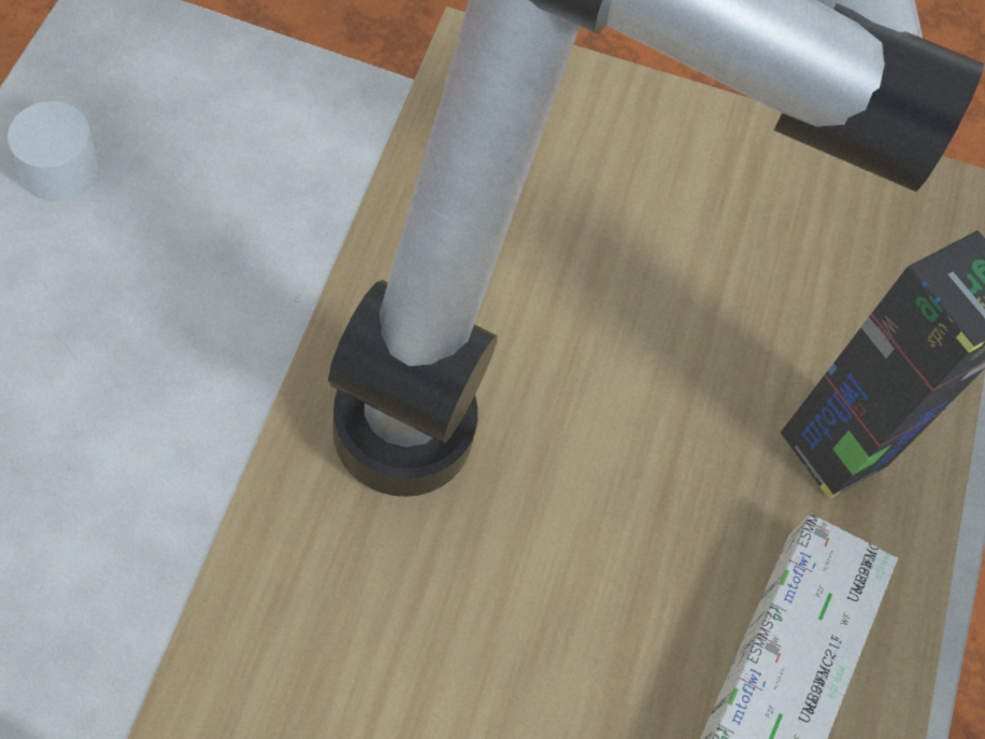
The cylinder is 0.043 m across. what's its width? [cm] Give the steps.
Actual size ~ 4.3 cm, as given
So the width is 4.3 cm.
